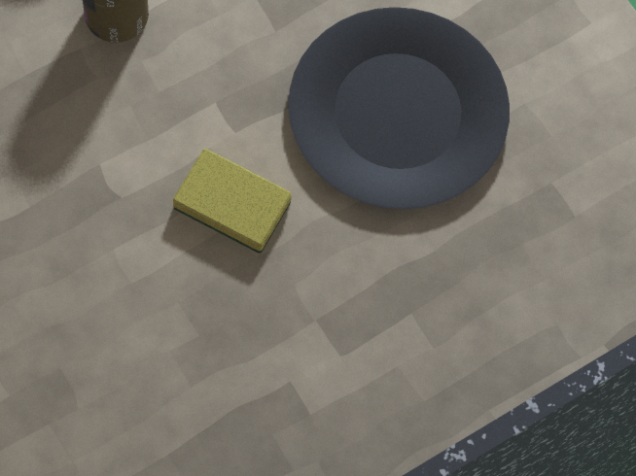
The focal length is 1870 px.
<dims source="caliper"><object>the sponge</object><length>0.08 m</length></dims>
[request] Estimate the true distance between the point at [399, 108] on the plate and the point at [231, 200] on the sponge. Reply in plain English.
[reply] Going straight from the point at [399, 108] on the plate to the point at [231, 200] on the sponge covers 0.16 m.
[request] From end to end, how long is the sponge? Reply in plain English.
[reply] The span of the sponge along its longest direction is 0.08 m.
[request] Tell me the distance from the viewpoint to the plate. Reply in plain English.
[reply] The z-distance from the camera to the plate is 1.48 m.
